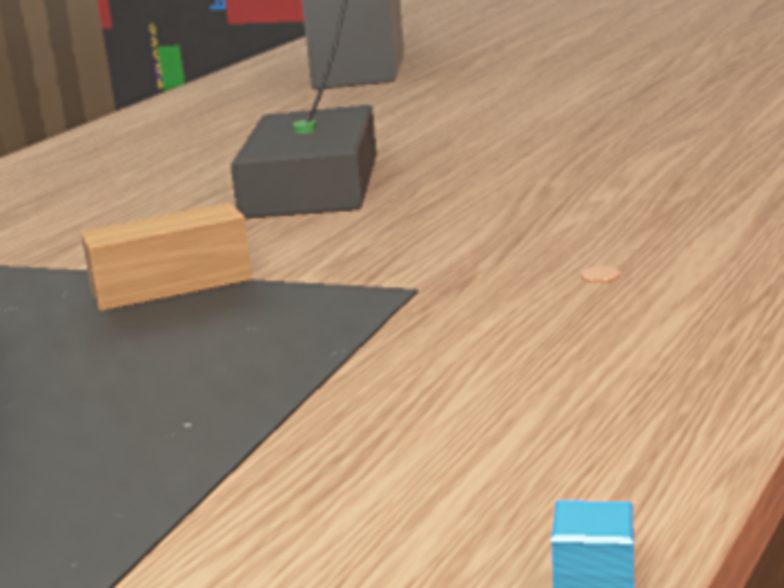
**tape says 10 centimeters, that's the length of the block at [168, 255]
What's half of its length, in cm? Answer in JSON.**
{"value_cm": 5}

